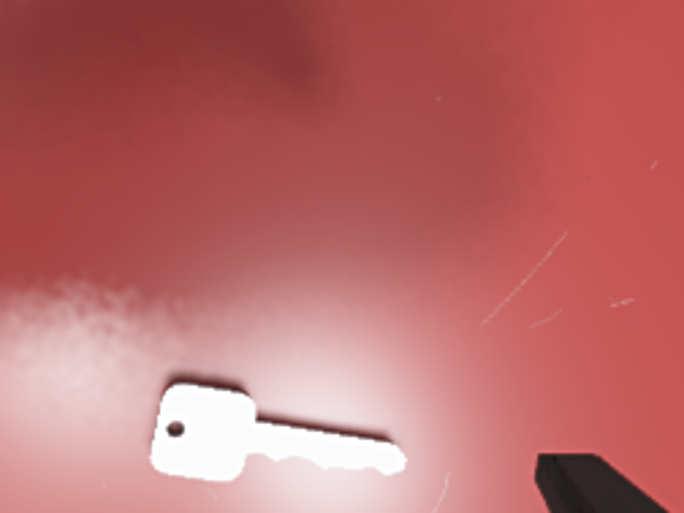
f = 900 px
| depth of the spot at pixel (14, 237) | 15.9 centimetres |
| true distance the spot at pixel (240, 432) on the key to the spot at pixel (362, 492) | 3.1 centimetres |
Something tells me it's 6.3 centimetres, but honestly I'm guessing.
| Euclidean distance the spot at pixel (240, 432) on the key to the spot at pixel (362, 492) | 3.1 centimetres |
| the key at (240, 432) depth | 17.5 centimetres |
